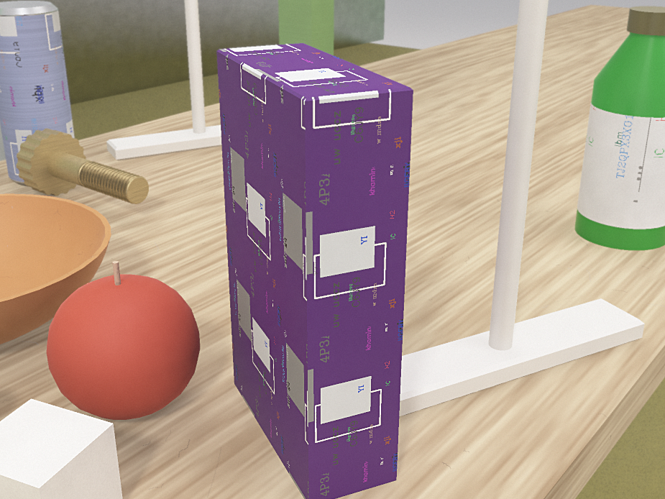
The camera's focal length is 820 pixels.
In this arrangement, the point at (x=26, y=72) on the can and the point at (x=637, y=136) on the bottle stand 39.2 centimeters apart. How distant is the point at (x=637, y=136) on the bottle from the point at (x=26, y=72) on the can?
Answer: 39.2 centimeters
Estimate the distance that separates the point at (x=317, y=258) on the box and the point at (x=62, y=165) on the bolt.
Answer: 35.1 centimeters
